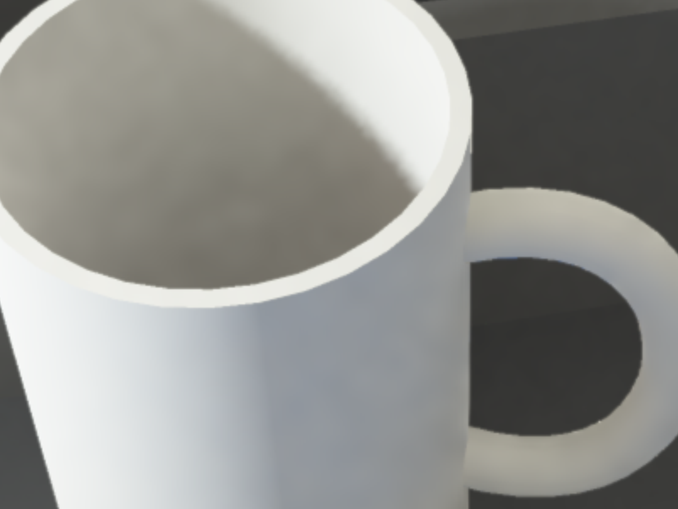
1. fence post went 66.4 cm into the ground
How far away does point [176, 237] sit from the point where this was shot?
That's 32.8 cm.
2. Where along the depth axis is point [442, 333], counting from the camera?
The camera is 27.3 cm from point [442, 333].
